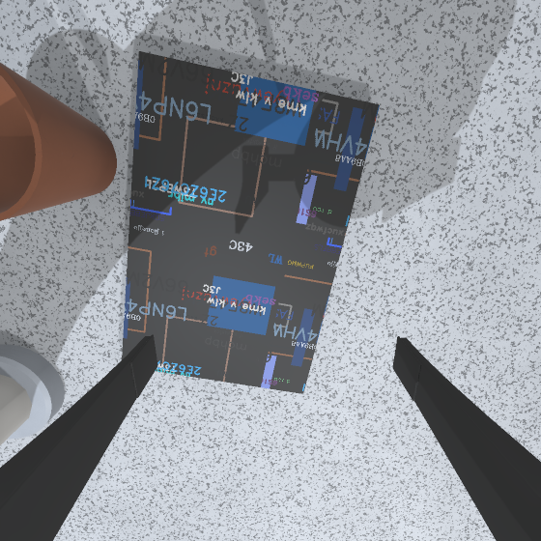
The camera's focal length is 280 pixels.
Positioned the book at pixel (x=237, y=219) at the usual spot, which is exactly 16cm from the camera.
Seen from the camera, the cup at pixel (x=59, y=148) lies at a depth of 11cm.
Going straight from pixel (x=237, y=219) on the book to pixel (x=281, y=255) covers 3cm.
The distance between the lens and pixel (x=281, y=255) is 17cm.
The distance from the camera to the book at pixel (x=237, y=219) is 16cm.
